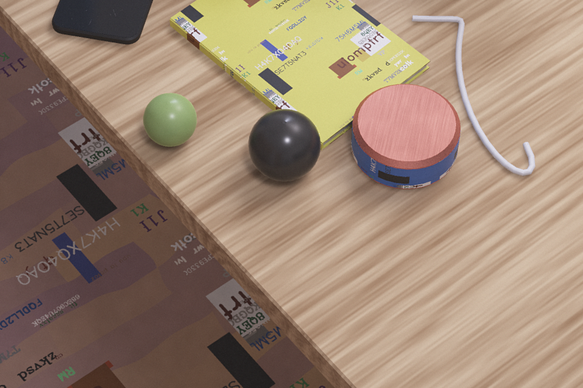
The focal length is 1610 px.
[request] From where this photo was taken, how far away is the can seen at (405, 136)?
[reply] about 4.1 feet
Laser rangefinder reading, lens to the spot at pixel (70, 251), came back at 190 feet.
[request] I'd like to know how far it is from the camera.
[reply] I think there's been a mix-up: it looks like 6.9 feet, not 190 feet.
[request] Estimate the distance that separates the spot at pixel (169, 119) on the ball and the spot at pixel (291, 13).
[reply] about 0.6 feet
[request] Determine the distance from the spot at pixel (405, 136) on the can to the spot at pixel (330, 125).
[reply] about 0.2 feet
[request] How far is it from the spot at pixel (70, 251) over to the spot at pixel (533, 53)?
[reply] about 3 feet
